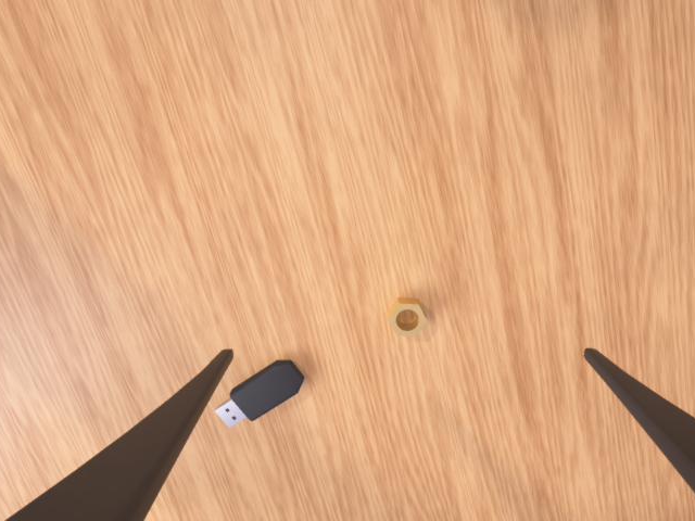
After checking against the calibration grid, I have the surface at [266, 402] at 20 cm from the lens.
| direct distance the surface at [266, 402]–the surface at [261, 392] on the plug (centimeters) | 0.5 |
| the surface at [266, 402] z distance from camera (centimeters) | 20 |
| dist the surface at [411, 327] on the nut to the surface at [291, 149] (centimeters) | 7.9 |
